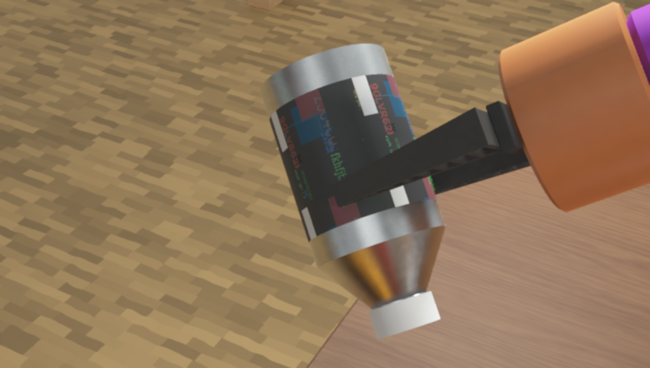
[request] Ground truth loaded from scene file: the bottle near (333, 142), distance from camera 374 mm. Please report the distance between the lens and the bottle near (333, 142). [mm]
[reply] 374 mm.
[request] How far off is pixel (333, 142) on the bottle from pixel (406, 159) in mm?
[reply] 44 mm.
